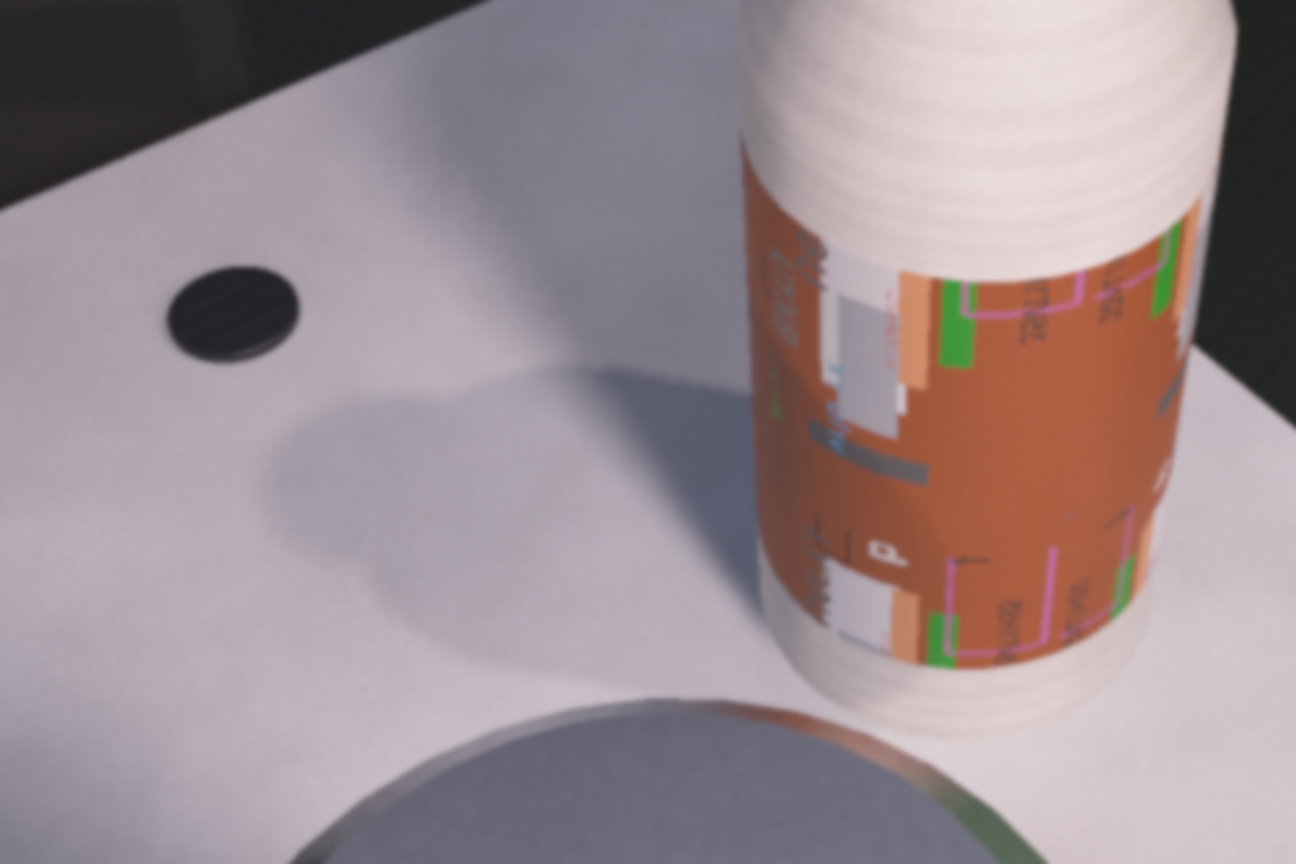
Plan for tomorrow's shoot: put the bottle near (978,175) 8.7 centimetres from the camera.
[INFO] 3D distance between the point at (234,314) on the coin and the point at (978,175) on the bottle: 15.8 centimetres
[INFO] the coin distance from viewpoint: 35 centimetres
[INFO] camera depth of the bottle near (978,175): 23.2 centimetres
